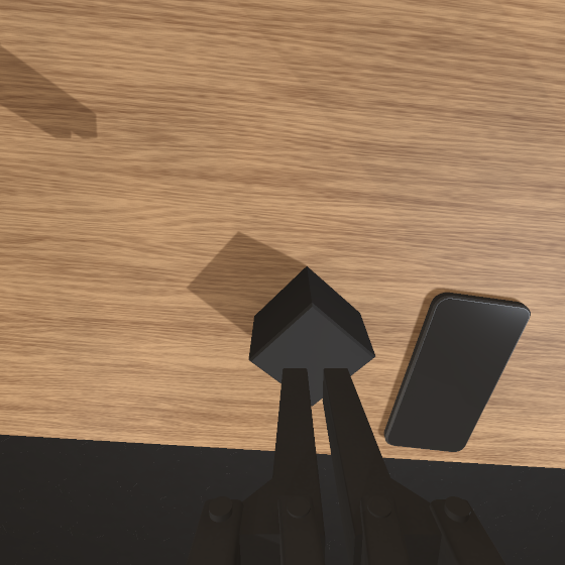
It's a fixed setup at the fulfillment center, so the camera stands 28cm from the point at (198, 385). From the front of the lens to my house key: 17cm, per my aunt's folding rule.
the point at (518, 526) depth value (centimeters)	145
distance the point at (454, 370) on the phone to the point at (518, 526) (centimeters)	165
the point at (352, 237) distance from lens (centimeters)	23
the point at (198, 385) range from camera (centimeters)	28
